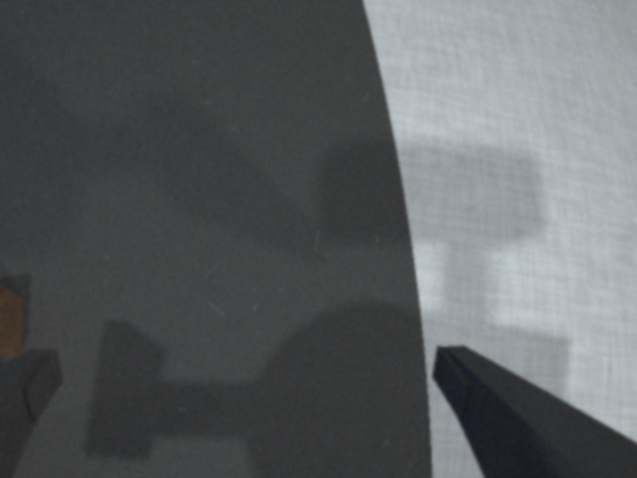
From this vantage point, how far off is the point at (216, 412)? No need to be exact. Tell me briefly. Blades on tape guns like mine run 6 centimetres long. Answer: Somewhere near 15 centimetres.
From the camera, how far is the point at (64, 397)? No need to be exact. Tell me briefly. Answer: About 15 centimetres.
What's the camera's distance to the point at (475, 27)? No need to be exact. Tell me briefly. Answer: Somewhere near 24 centimetres.
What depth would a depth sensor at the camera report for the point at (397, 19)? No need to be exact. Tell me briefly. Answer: Depth: 23 centimetres.
